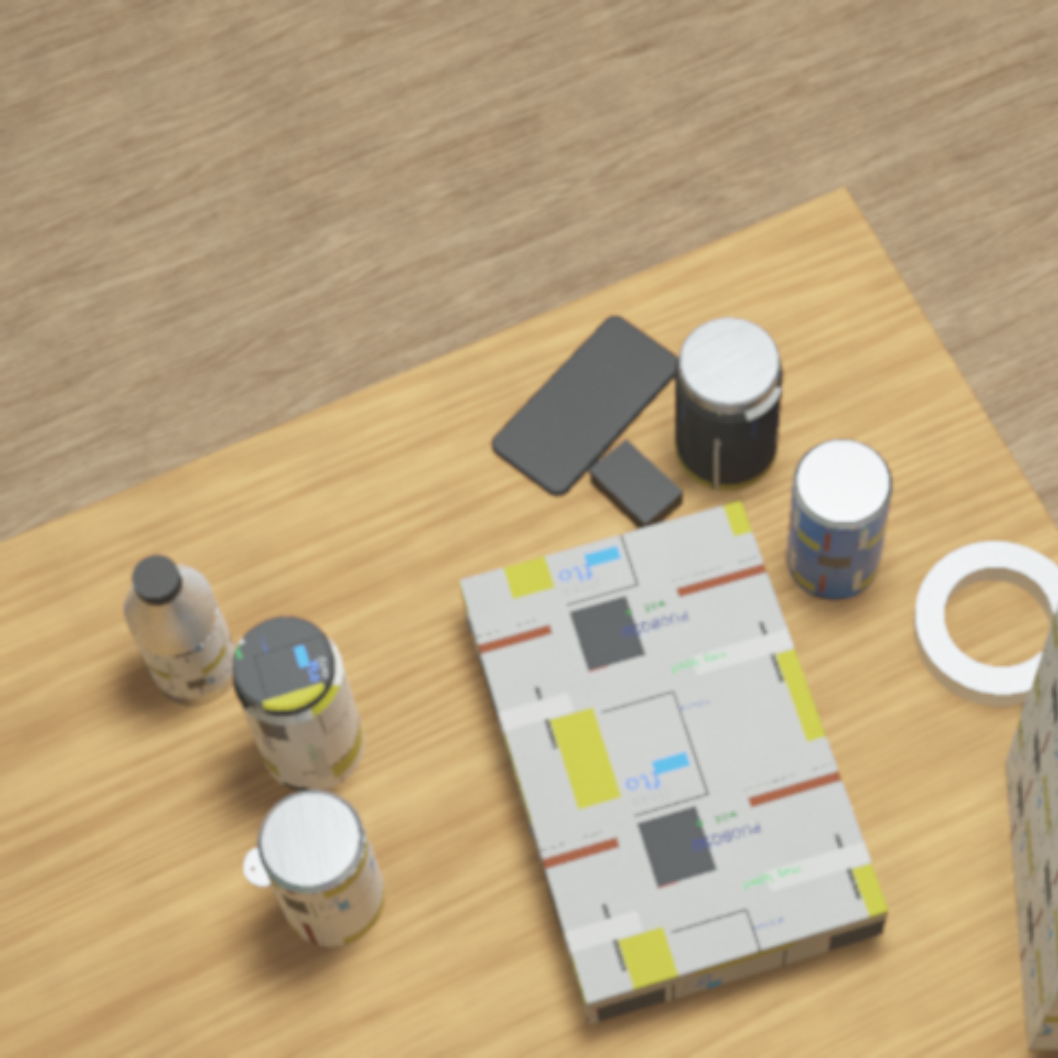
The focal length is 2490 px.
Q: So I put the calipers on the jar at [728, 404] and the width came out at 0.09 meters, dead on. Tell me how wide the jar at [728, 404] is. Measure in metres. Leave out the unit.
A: 0.09
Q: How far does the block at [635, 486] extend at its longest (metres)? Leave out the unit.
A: 0.08
